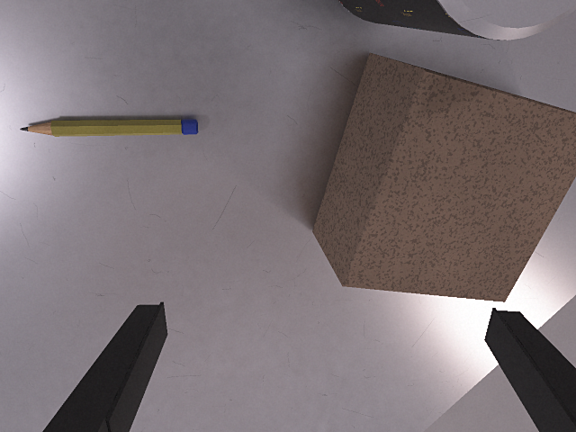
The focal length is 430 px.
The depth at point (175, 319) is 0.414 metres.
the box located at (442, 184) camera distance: 0.302 metres.
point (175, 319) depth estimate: 0.414 metres.
